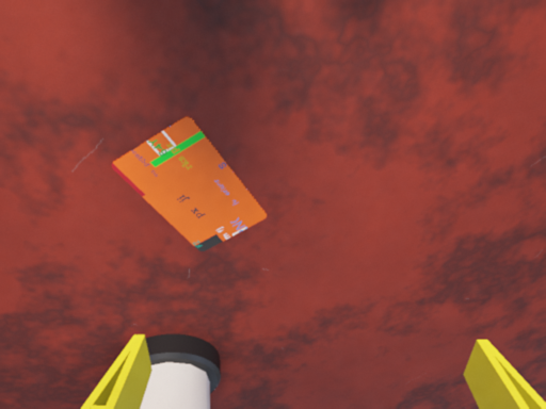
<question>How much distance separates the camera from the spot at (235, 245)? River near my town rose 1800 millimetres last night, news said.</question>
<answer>259 millimetres.</answer>
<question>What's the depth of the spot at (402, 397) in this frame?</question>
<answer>455 millimetres.</answer>
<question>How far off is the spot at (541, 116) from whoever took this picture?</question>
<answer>233 millimetres.</answer>
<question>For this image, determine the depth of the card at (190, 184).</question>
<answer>223 millimetres.</answer>
